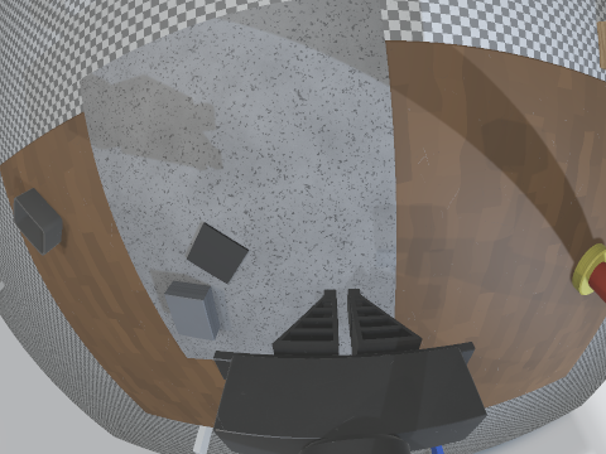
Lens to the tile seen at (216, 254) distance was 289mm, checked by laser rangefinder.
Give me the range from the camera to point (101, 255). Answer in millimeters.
~317mm.

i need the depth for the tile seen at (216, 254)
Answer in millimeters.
289mm.

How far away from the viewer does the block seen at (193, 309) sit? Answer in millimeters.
~296mm.

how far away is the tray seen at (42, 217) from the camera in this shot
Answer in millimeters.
~269mm.

